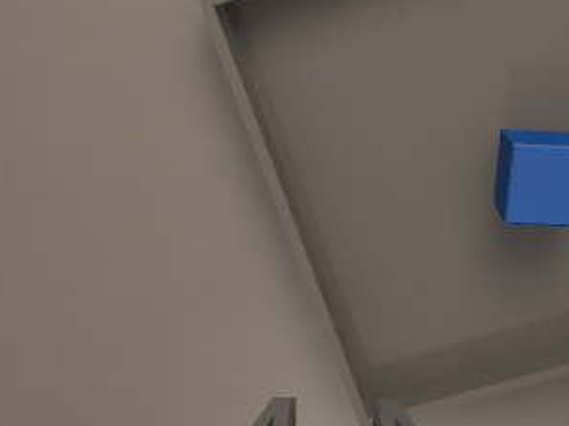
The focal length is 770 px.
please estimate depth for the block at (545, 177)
It's 28 centimeters away.

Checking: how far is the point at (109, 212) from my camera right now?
Looks like 34 centimeters.

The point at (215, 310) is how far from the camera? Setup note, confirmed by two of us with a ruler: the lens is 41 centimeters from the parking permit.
I'd estimate 34.8 centimeters.

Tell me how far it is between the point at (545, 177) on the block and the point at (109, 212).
Approximately 18.4 centimeters.

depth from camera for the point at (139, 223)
Estimated at 34 centimeters.

